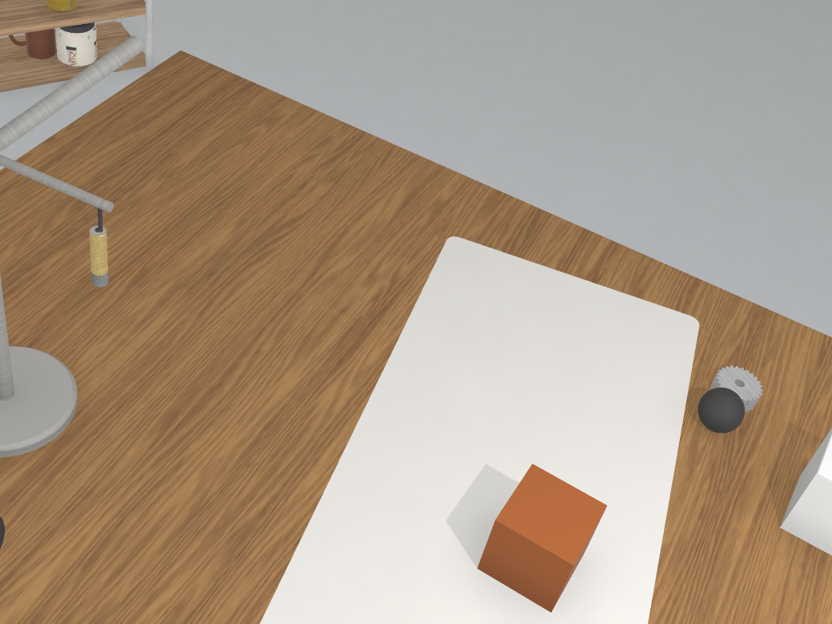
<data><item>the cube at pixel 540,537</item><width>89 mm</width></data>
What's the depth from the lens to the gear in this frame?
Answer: 1375 mm
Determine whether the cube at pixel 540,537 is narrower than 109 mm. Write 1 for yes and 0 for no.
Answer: 1
